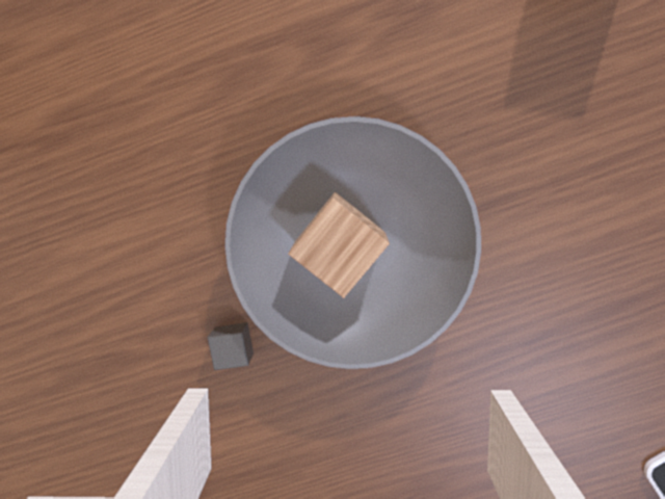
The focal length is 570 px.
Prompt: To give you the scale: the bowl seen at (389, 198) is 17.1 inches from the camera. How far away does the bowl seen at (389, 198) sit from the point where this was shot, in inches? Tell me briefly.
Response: 17.1 inches from the camera.

